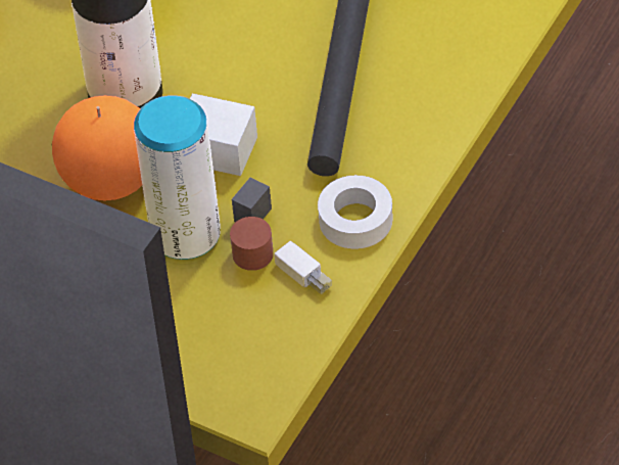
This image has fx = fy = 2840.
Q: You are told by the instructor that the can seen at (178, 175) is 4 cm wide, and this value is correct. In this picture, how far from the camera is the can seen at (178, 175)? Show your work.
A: Actual span = 4.0 cm (from the question)
Edge pixels: (142, 182), (213, 172)
Apparent span = √((213 - 142)² + (182 - 172)²) = 72 px
Depth = focal length × actual span / apparent span = 2840 × 4.0 / 72 = 157.8 cm
